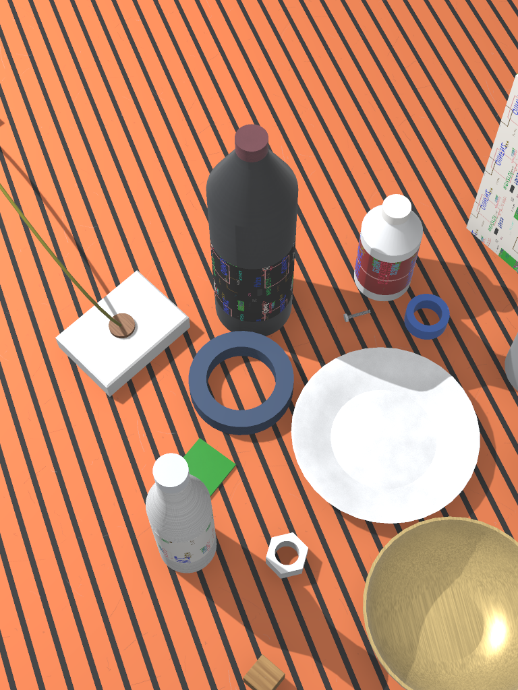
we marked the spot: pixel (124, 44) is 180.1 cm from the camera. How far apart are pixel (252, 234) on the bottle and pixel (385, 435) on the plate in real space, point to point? 37 cm
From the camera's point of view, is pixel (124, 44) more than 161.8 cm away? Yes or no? yes
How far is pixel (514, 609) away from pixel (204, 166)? 82.1 cm
